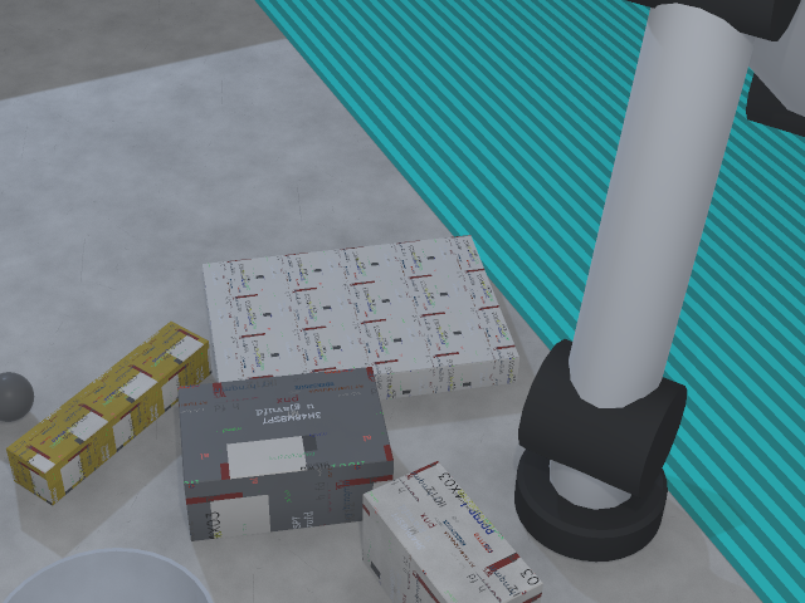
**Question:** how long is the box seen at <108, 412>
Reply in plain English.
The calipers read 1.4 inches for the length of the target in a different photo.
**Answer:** It comes to about 7.4 inches.

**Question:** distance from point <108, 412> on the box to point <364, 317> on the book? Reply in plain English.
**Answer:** They're about 9.2 inches apart.

